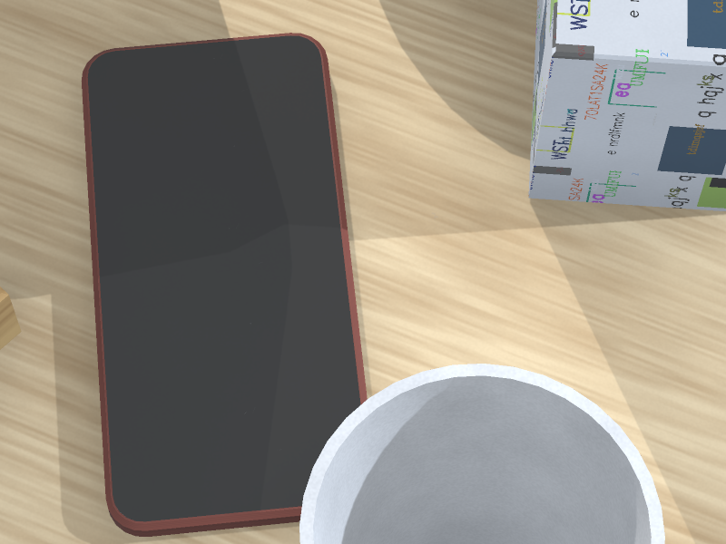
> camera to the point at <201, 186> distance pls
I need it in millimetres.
599
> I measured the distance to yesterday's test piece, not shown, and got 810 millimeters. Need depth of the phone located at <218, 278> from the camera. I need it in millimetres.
586
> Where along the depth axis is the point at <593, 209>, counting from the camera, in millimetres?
605
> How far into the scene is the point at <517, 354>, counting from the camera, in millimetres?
586
